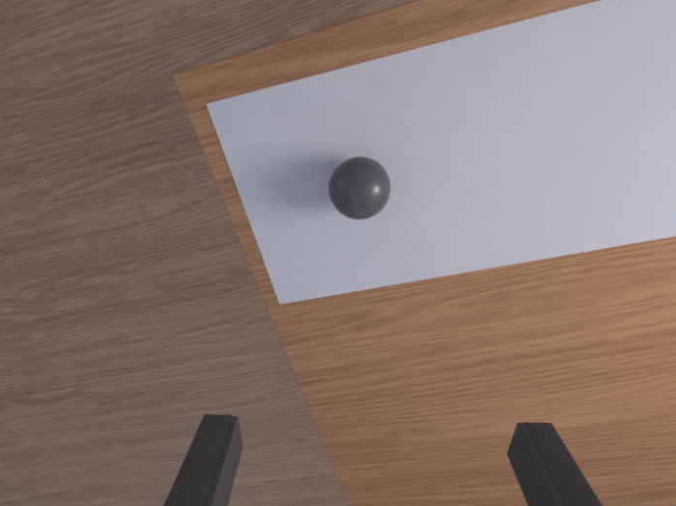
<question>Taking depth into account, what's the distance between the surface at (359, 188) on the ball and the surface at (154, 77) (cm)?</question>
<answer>99.7</answer>
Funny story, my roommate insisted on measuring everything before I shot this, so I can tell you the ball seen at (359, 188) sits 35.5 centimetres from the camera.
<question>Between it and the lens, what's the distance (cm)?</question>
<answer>35.5</answer>
